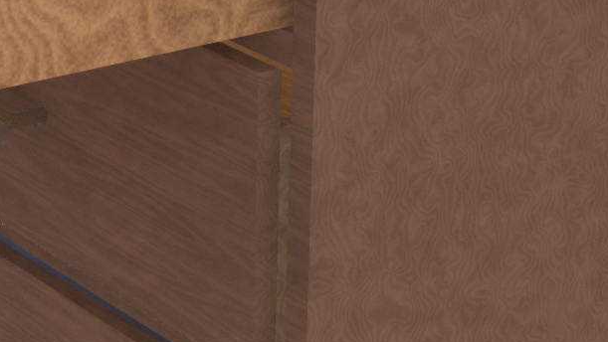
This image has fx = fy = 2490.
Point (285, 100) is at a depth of 138.8 cm.
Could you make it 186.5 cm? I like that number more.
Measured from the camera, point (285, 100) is 138.8 cm away.
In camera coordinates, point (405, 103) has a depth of 103.9 cm.
